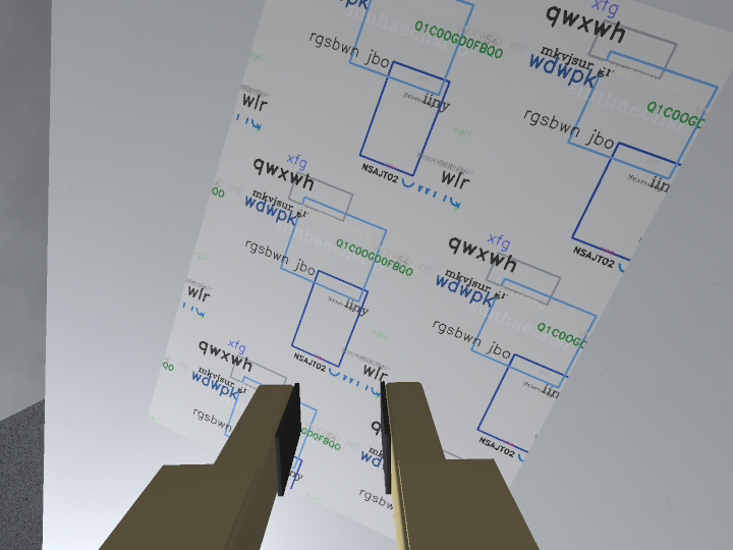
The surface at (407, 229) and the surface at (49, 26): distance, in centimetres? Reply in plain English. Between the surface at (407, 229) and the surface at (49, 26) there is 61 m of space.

About 61.3 centimeters, going by the photo. Is 61 m a typo?

